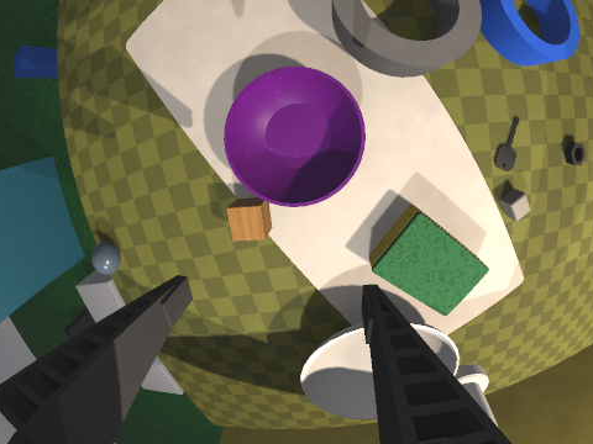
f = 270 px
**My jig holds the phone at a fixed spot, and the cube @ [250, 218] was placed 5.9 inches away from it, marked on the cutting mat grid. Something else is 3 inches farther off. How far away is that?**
8.9 inches.

